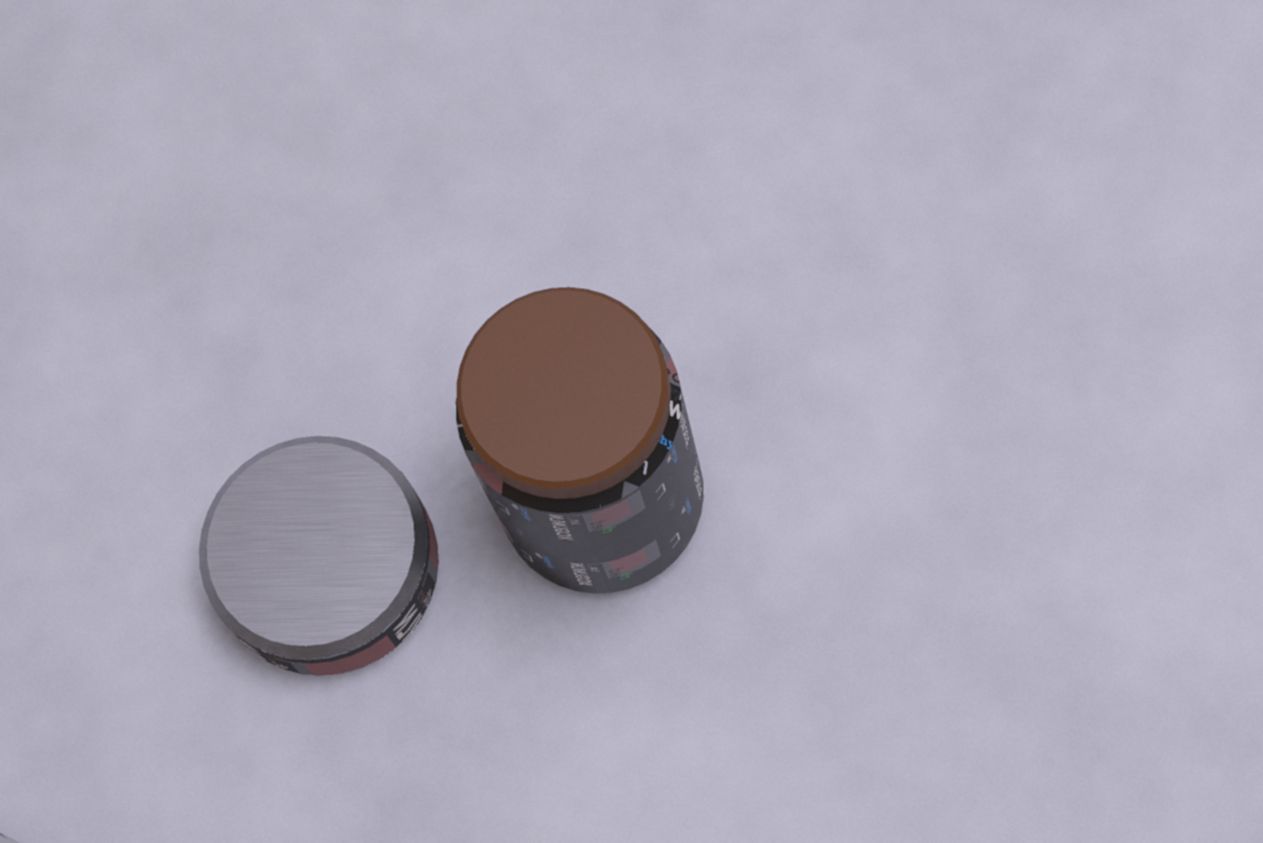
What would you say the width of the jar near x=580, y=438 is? 74 mm.
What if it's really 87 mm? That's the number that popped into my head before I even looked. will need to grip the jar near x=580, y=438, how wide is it 74 mm.
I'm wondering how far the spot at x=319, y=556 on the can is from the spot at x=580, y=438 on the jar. 145 mm.
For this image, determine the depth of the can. 997 mm.
